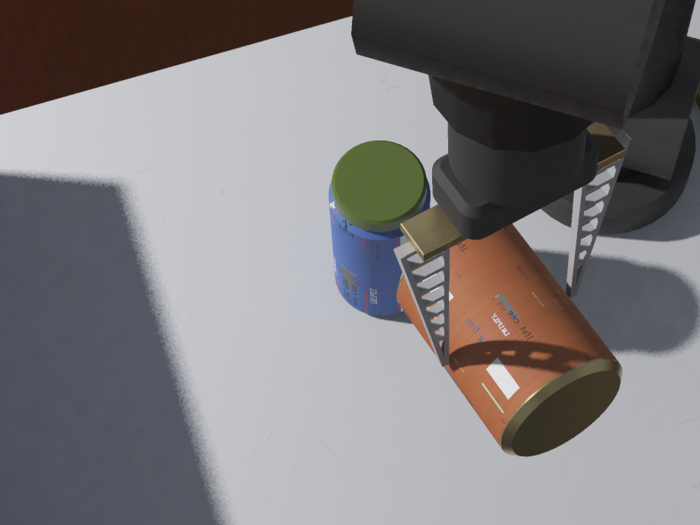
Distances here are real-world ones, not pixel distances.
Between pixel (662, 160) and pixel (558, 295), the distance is 0.366 metres.
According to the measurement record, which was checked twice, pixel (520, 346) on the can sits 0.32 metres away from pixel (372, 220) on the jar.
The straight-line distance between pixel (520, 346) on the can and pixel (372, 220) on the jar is 0.32 metres.
